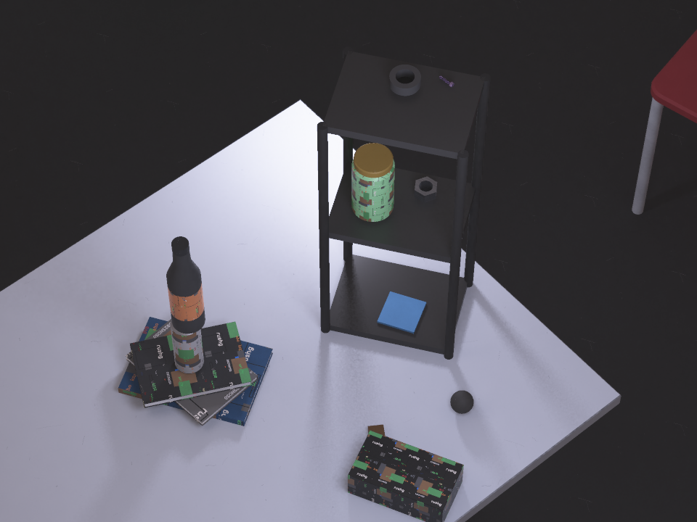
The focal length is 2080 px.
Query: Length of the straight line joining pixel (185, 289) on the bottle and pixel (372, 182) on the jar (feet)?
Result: Somewhere around 1.2 feet.
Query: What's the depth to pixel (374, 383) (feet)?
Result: Its depth is about 12.6 feet.
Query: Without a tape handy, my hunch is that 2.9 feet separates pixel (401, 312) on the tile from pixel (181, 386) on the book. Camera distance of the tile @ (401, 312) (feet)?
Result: 12.8 feet.
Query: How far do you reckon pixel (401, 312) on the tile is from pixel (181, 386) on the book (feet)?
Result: approx 1.4 feet
